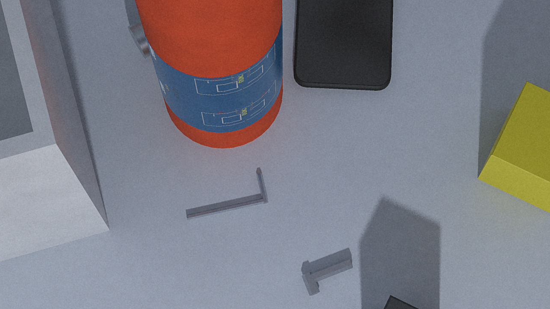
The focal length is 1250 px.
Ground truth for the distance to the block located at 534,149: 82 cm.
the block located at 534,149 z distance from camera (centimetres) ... 82
